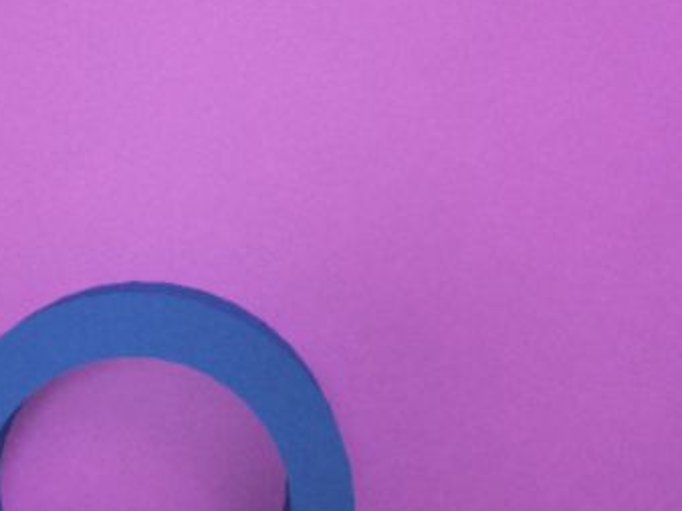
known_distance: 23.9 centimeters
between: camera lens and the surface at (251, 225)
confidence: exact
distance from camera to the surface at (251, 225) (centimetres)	23.9
